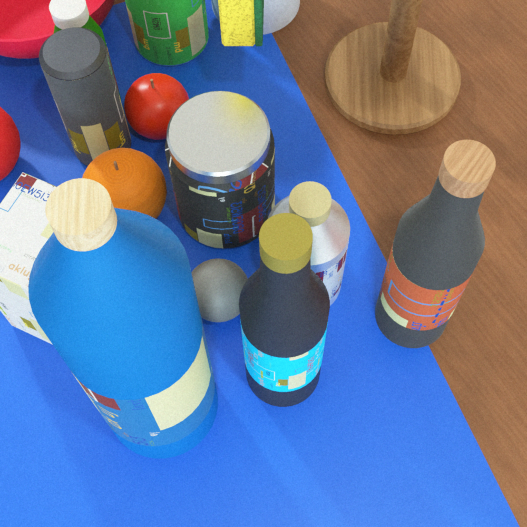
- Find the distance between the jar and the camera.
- That's 60.9 cm.
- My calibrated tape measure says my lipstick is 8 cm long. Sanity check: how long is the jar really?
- Somewhere around 13.6 cm.
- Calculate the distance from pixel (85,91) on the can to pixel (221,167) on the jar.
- About 13.4 cm, straight-line.
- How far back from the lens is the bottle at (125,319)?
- I'd estimate 41.2 cm.
